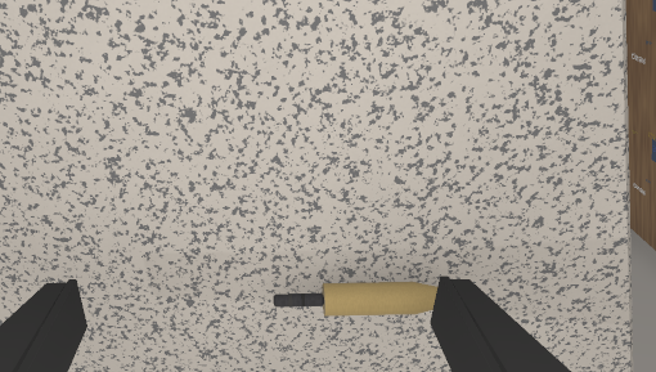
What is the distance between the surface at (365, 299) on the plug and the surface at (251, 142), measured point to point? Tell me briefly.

My estimate is 53 millimetres.

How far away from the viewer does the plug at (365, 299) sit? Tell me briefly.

Approximately 127 millimetres.

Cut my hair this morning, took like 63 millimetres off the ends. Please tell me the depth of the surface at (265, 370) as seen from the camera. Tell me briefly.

Its depth is about 151 millimetres.

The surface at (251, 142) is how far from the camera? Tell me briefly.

I'd say 106 millimetres.

